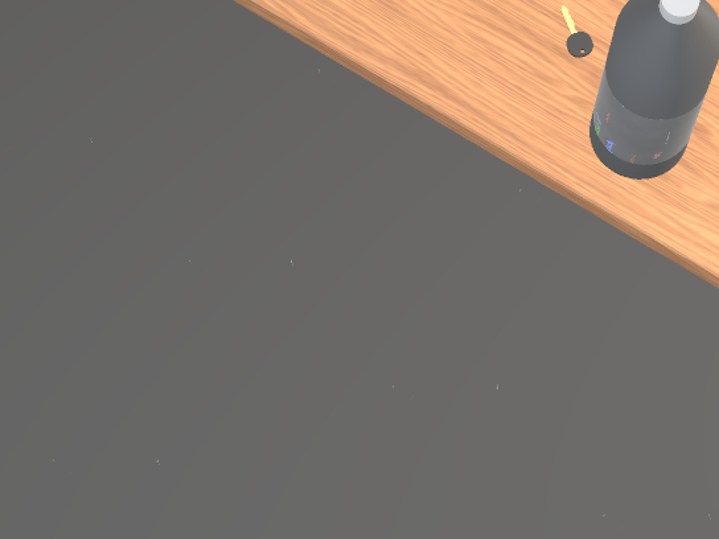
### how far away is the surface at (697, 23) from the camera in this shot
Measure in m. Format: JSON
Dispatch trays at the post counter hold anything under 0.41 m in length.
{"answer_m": 2.11}

